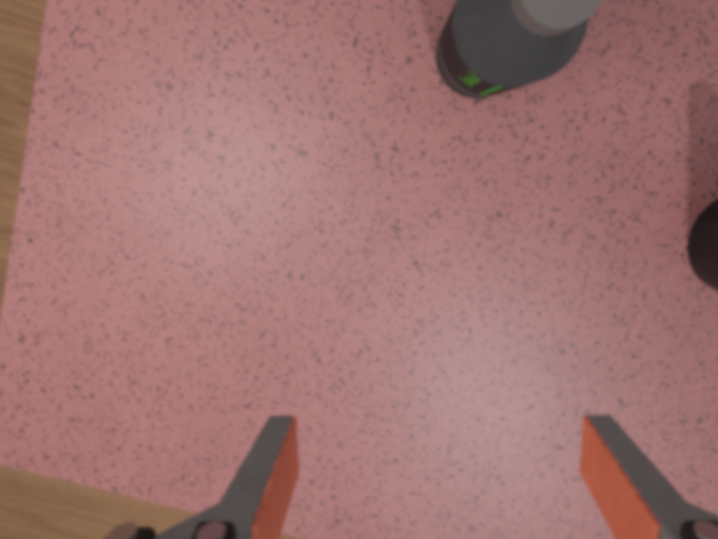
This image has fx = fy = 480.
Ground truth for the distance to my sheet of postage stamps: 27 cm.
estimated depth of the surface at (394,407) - 38.8 cm
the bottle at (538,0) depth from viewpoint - 15.1 cm
